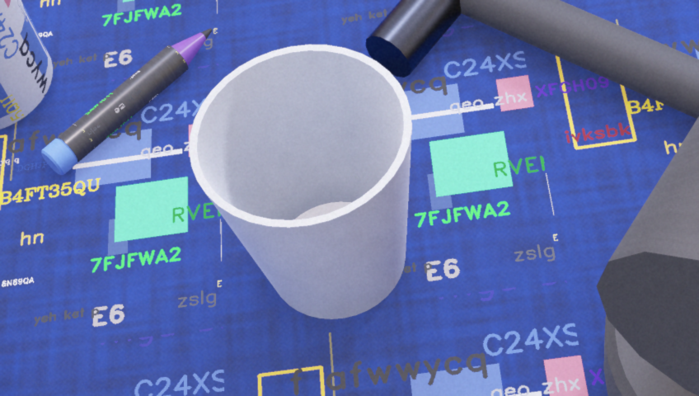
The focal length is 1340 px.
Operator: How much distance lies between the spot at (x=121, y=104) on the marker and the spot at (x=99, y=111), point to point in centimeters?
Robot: Approximately 1.1 centimeters.
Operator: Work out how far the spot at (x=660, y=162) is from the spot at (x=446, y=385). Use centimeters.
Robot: They're about 14.4 centimeters apart.
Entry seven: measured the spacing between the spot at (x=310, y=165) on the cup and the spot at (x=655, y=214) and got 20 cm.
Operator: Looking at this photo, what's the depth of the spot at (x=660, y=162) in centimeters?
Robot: It's 60.2 centimeters away.
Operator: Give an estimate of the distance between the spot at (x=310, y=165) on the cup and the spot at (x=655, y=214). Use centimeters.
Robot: That's given as 20 centimeters.
